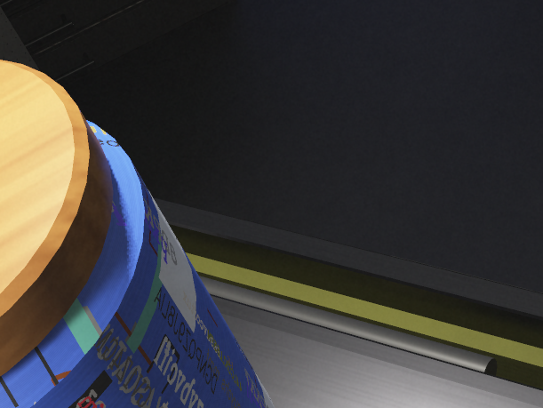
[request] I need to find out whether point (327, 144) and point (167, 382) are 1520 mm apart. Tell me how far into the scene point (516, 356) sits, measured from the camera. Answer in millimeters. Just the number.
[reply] 519
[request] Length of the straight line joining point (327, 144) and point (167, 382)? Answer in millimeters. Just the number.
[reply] 1787
